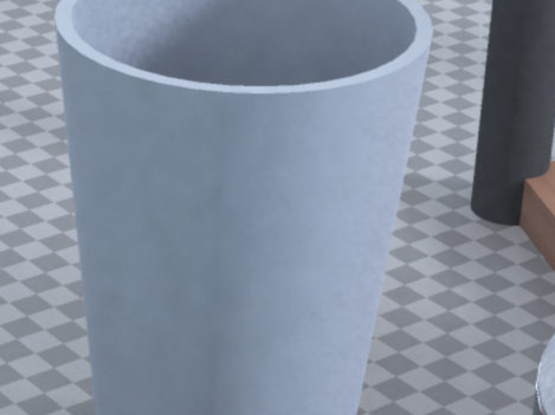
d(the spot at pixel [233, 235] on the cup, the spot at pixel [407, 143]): 40 mm
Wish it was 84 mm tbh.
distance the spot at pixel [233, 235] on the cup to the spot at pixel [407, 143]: 40 mm
